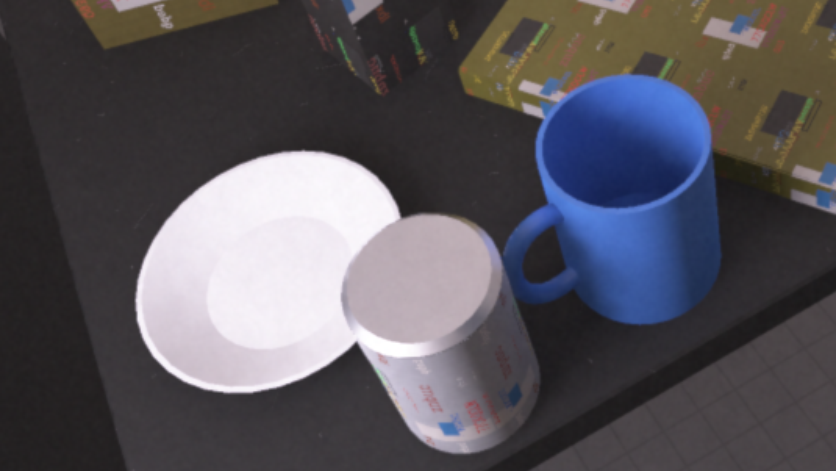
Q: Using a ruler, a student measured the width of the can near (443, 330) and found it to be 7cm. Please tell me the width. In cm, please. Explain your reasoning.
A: Actual size = 7.0 cm, as given
No estimate is needed, so the answer is 7.0 cm.
